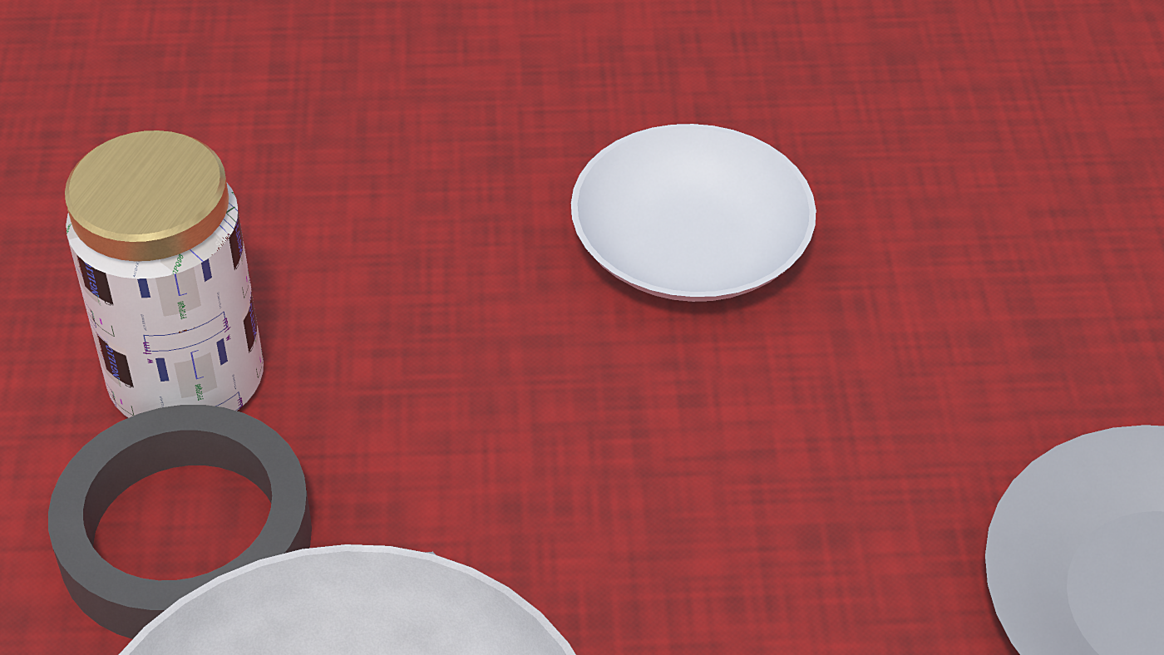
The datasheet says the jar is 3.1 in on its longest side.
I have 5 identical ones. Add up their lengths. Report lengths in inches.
Going by the figure you gave, it's 15.5 in.
